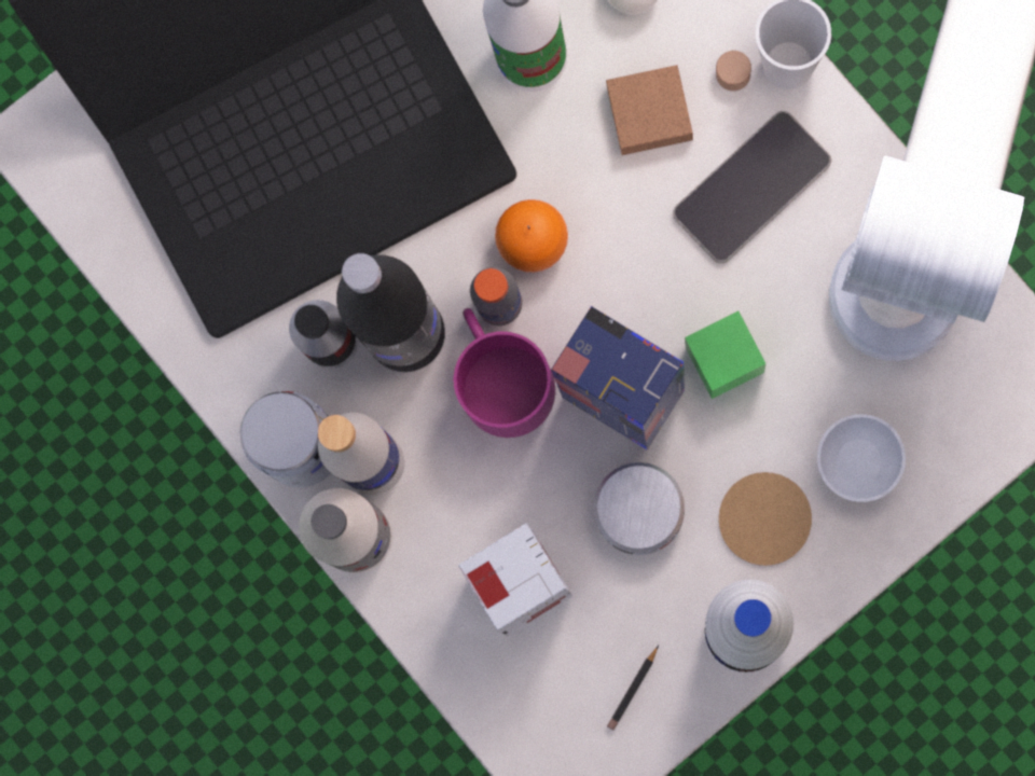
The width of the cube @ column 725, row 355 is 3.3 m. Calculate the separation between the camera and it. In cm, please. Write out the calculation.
3.3 m can't be right, so I'll go by the picture.
Physical span ≈ 5.8 cm
Edges: (697, 368), (753, 340)
Span in the image = sqrt((753 - 697)^2 + (368 - 340)^2) = 63 px
Focal length ≈ 2290 px
Depth = focal length * physical span / span in the image = 2290 * 5.8 / 63 = 210.8 cm
